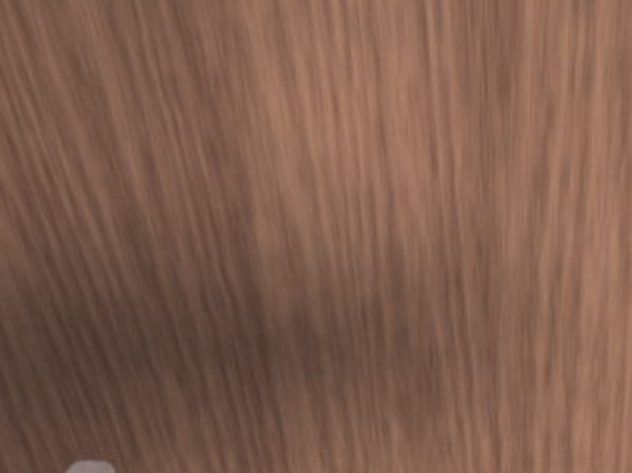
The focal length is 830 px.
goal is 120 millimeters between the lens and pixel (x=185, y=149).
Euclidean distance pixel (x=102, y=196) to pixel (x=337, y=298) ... 51 millimeters
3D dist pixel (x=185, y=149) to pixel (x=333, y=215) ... 31 millimeters
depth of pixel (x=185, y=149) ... 153 millimeters
